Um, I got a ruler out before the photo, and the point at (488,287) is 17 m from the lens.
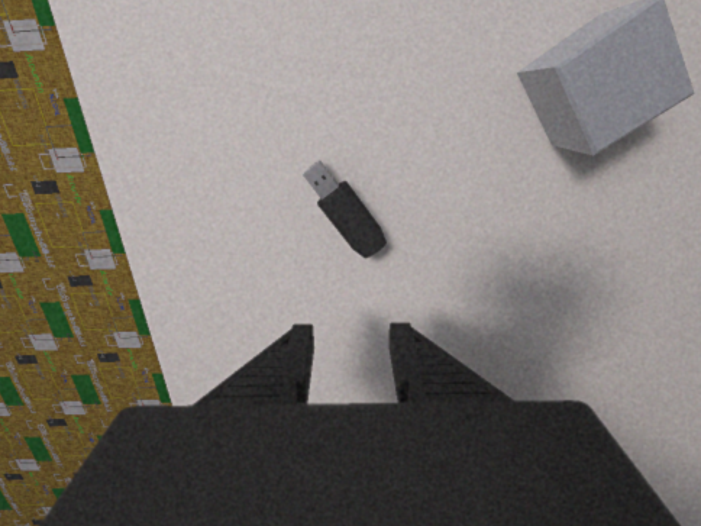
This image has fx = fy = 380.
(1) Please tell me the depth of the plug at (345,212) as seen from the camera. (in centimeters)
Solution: 14.4 cm
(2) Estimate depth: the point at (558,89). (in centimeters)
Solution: 11.5 cm
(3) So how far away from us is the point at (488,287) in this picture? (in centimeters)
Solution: 17 m can't be right. It looks like about 17 cm.
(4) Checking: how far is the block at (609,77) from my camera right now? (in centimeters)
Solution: 10.9 cm
